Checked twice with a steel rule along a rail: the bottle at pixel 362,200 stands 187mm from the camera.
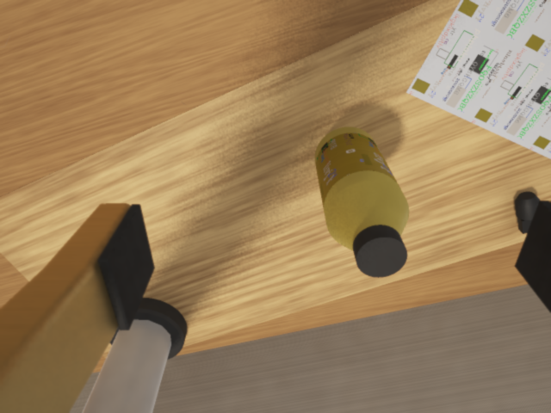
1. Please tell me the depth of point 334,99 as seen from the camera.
248mm
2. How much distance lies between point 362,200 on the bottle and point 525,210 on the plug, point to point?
156mm
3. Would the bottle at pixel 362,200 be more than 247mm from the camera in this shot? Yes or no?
no
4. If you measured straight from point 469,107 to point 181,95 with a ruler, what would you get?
181mm
